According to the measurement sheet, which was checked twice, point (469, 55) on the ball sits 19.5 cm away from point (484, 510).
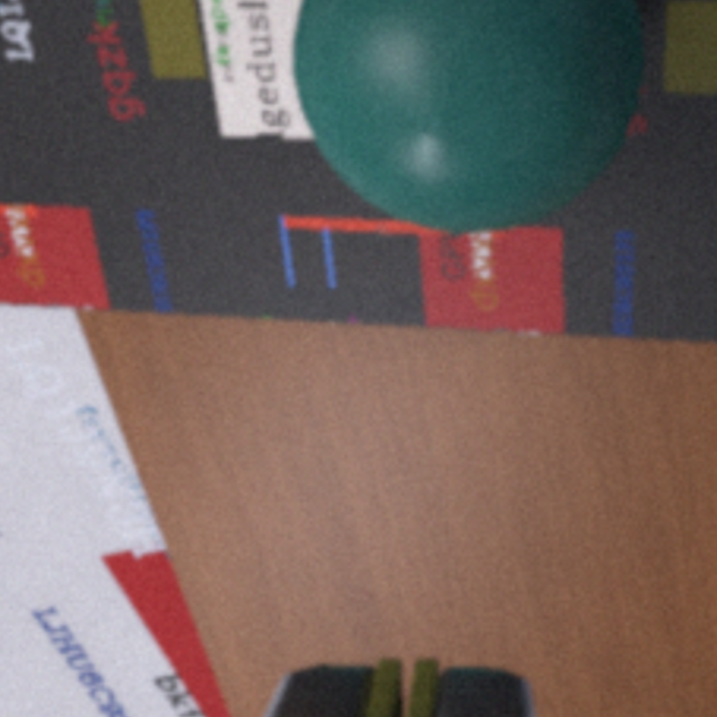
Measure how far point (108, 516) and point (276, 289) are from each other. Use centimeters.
13.3 cm
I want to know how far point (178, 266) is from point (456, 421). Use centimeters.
9.1 cm
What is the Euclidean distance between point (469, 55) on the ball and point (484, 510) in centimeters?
19.5 cm
